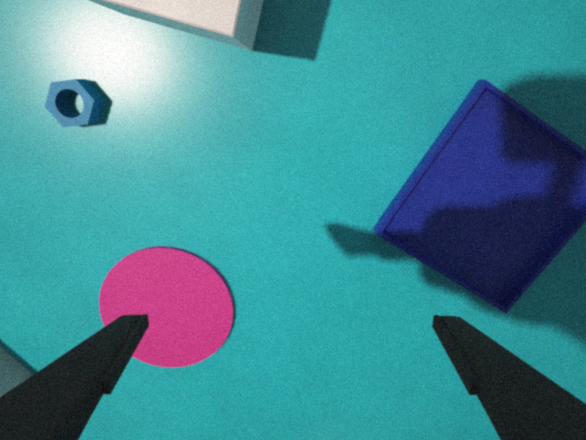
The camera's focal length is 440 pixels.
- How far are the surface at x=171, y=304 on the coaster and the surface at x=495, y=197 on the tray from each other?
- 8.9 inches
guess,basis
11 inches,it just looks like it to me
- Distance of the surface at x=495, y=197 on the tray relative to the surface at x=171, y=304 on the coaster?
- 8.9 inches
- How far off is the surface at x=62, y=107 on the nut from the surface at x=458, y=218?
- 10 inches
